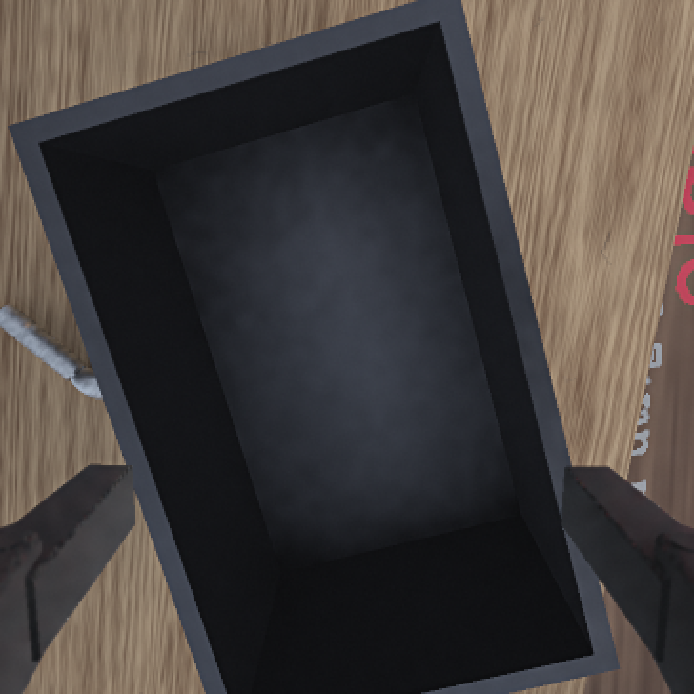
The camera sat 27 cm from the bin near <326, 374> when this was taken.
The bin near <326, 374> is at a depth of 27 cm.
